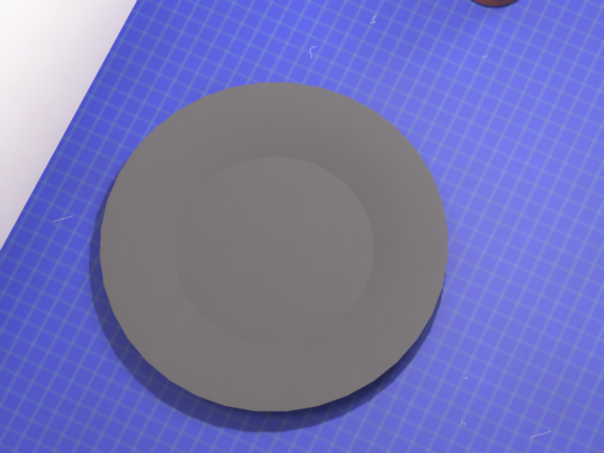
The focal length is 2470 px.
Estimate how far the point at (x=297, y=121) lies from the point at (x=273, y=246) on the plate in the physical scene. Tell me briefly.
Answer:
Just about 0.09 metres.
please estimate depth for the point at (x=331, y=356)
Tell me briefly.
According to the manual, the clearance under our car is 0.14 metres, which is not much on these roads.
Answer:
That's 1.63 metres.
